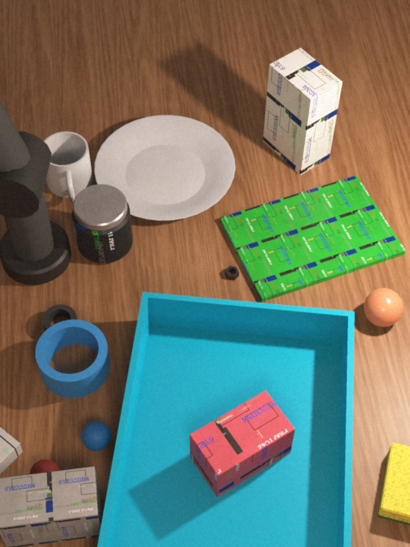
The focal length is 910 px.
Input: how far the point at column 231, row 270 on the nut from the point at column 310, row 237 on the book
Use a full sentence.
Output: The straight-line distance between the point at column 231, row 270 on the nut and the point at column 310, row 237 on the book is 5.4 inches.
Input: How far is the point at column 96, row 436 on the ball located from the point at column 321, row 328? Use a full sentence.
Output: The distance from the point at column 96, row 436 on the ball to the point at column 321, row 328 is 13.9 inches.
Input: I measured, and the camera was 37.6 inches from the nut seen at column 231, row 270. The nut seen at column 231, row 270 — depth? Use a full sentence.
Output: The depth at the nut seen at column 231, row 270 is 37.6 inches.
